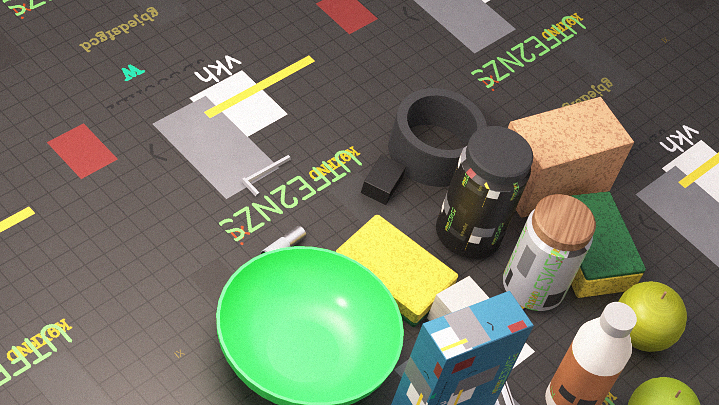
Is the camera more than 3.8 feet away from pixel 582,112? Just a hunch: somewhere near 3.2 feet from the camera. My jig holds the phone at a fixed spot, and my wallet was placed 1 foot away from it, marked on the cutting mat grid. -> Yes.
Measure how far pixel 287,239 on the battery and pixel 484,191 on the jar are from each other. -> 0.7 feet.
